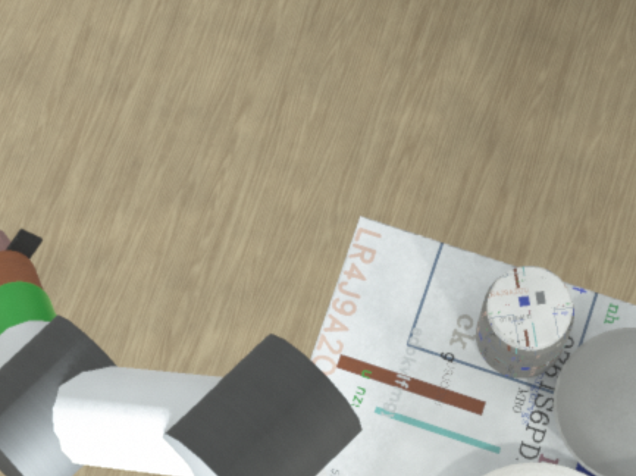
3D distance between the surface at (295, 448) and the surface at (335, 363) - 0.61 m
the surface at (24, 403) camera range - 2.17 m
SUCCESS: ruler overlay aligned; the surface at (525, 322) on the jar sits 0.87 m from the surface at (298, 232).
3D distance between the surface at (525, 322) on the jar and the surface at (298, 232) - 0.87 m
